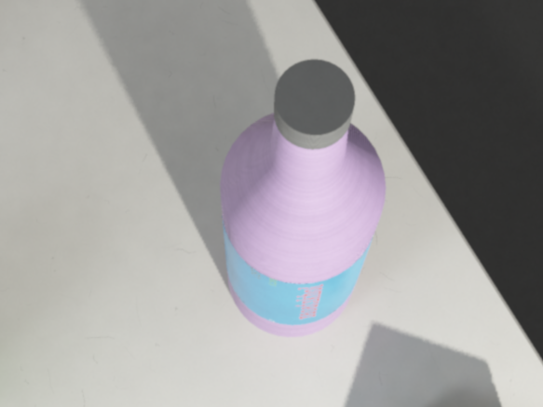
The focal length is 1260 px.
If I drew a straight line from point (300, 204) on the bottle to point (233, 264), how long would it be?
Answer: around 12.3 cm
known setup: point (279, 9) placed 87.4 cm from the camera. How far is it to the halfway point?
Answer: 43.7 cm
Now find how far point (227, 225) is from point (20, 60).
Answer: around 29 cm
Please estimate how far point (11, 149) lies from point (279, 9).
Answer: around 20.6 cm
